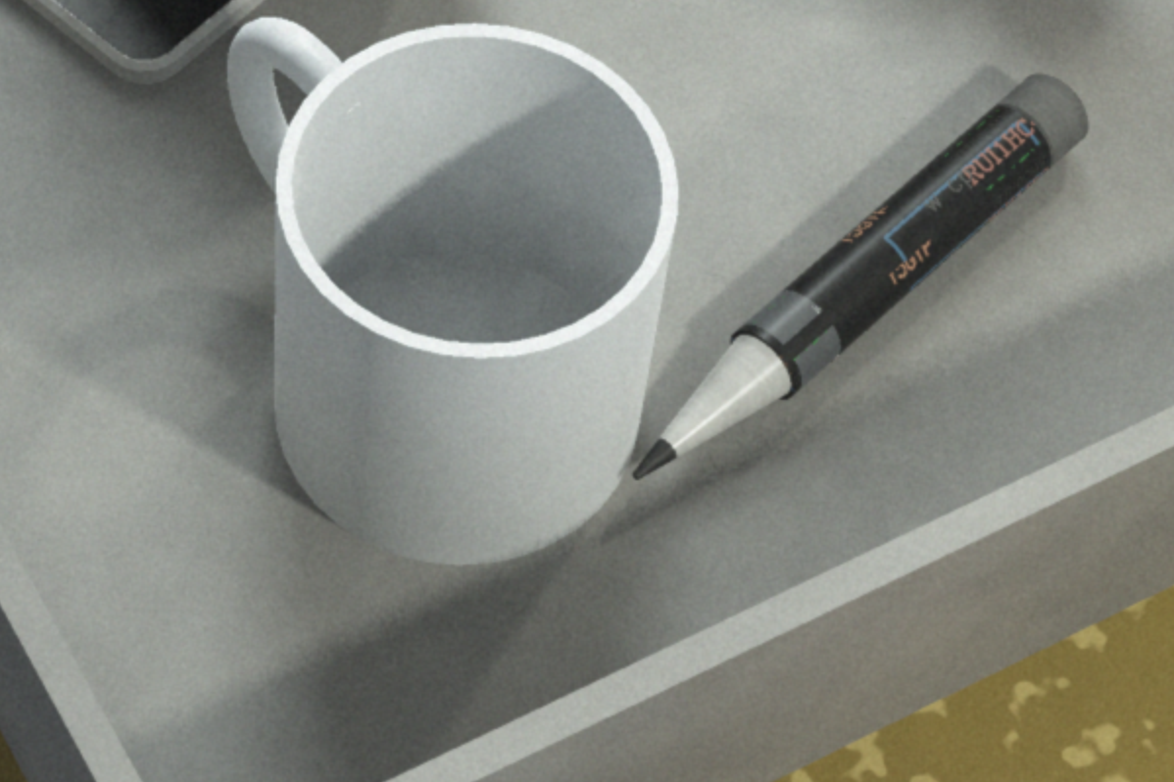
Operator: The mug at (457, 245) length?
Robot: 113mm.
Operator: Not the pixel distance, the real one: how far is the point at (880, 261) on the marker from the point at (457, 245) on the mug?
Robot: 92mm.
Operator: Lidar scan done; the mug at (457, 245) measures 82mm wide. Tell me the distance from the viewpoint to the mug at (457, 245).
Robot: 858mm.
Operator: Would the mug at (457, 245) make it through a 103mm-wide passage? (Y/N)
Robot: Y.
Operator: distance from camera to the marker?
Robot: 841mm.
